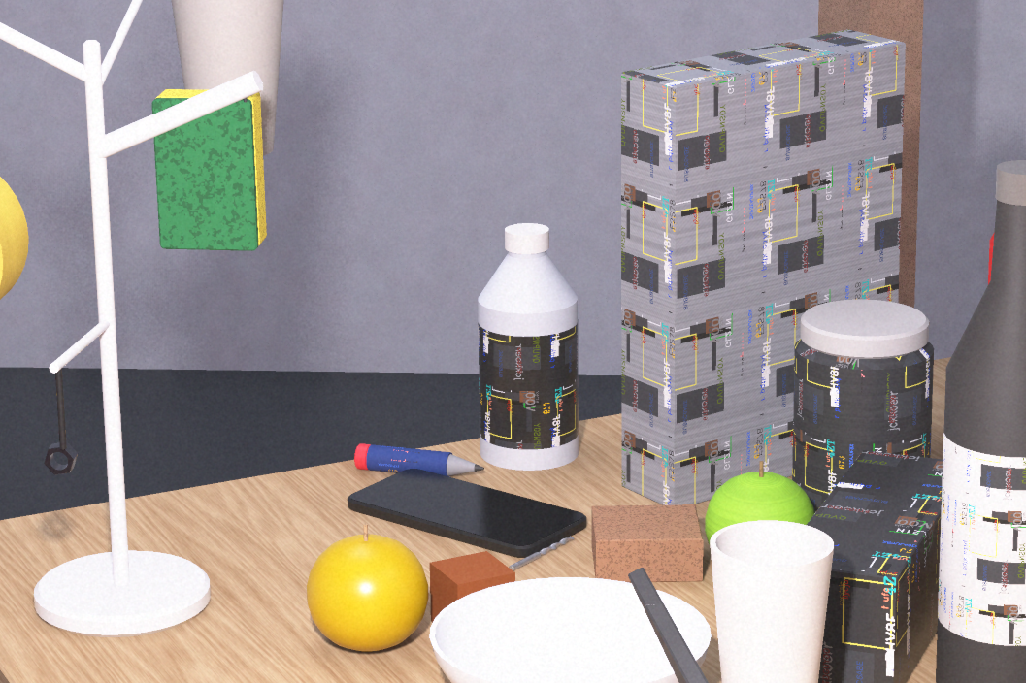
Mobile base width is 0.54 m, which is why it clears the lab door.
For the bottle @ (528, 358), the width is 0.07 m.
